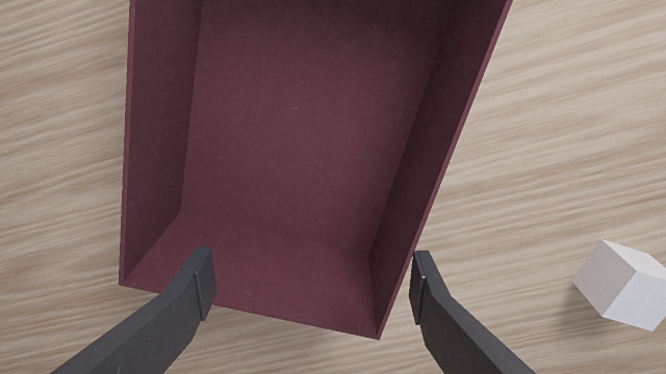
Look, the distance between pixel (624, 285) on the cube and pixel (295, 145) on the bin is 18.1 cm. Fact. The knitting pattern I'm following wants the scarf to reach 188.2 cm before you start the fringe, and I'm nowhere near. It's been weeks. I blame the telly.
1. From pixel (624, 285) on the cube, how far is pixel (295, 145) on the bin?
18.1 cm
